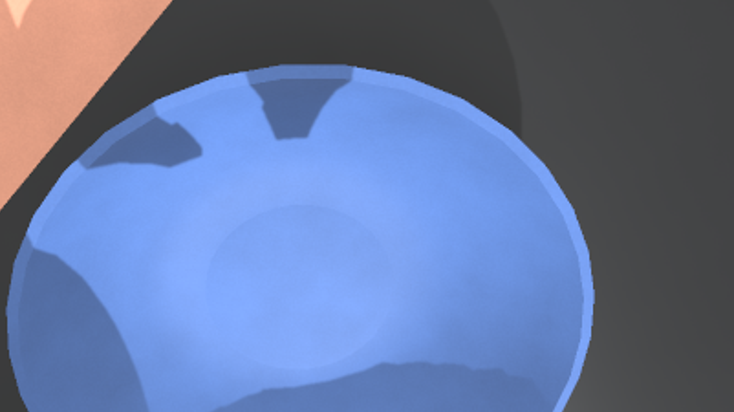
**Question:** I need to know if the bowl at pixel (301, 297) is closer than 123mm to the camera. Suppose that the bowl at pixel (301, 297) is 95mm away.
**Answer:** Yes.

